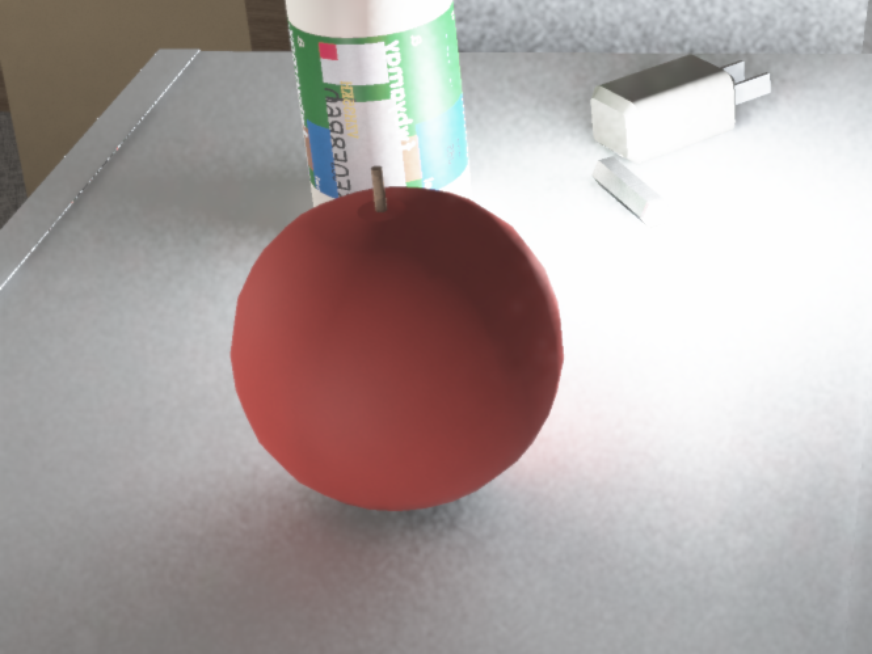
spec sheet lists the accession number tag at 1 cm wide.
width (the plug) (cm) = 2.7
